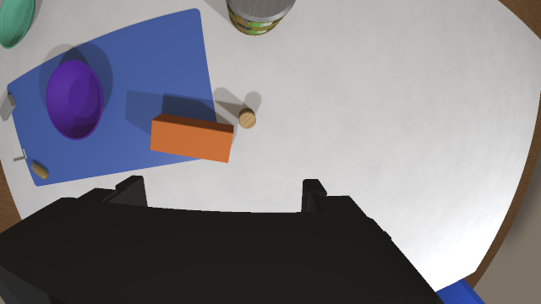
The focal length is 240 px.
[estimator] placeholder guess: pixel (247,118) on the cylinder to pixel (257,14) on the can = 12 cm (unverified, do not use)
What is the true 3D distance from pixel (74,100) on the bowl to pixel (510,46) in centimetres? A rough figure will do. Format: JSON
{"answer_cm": 100}
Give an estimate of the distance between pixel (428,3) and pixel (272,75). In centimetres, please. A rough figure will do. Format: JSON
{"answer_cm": 34}
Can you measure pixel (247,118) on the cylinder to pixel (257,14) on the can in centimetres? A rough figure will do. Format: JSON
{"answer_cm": 14}
